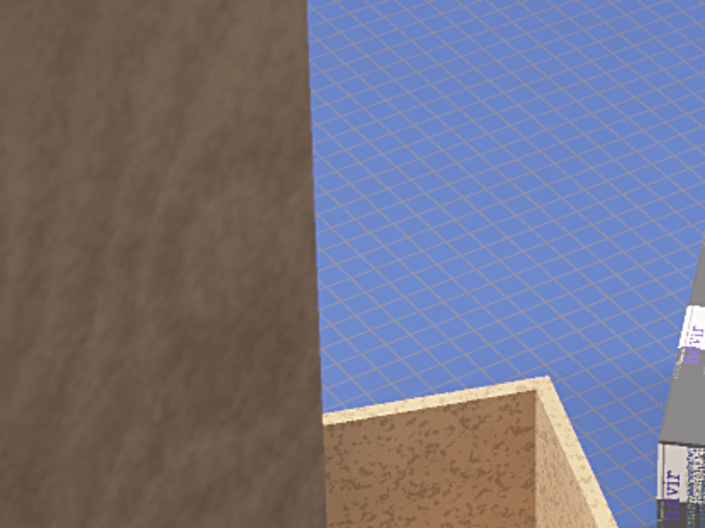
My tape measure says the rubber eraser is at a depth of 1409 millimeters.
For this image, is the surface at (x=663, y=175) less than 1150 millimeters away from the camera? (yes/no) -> no
